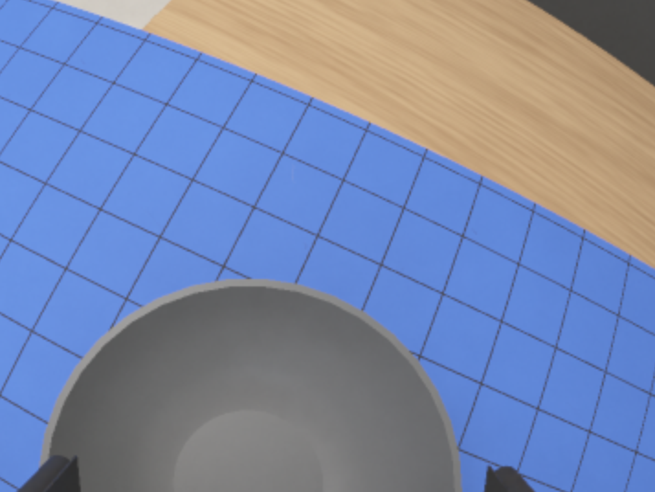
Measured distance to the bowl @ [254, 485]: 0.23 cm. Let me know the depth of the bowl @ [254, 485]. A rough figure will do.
0.23 cm can't be right. It looks like about 0.23 m.
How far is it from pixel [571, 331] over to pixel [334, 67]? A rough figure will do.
0.19 m
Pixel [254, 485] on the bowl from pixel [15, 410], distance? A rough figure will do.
0.11 m
